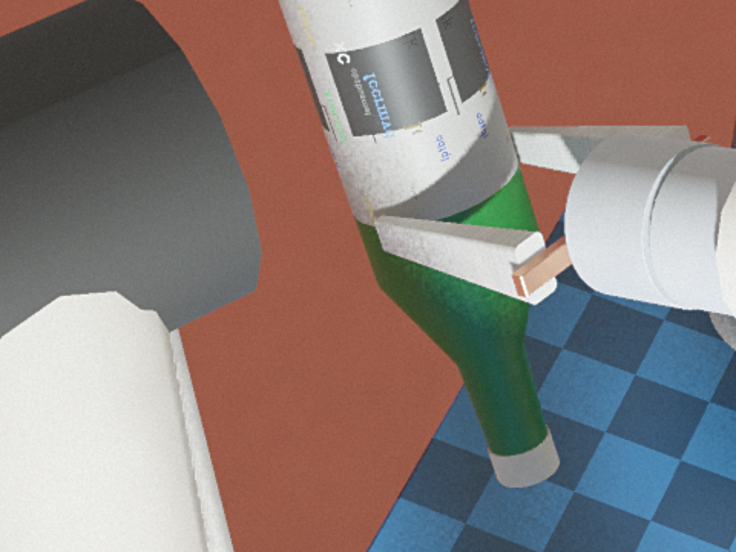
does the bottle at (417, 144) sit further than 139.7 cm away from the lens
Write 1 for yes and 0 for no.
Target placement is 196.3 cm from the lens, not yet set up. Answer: 0
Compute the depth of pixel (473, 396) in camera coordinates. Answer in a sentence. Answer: The camera is separated from pixel (473, 396) by 108.5 cm.
